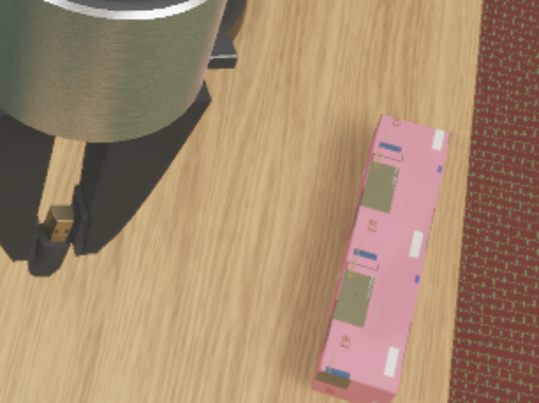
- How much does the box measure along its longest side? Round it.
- 0.18 m
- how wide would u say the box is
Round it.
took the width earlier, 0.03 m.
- 0.03 m
